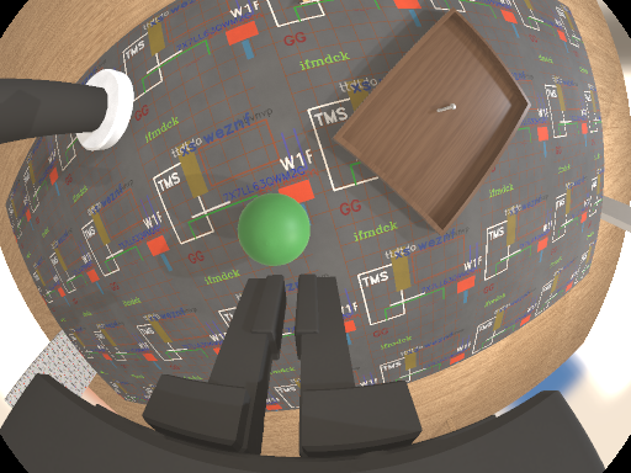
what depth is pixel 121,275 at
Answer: 22.3 centimeters
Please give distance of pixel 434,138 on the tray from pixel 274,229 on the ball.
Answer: 16.2 centimeters
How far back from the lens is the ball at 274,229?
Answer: 15.1 centimeters
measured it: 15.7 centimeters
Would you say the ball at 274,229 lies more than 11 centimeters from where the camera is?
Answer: yes
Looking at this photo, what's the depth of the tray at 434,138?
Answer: 18.6 centimeters
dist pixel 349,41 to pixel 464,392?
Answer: 298.9 centimeters
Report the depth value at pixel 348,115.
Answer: 18.2 centimeters
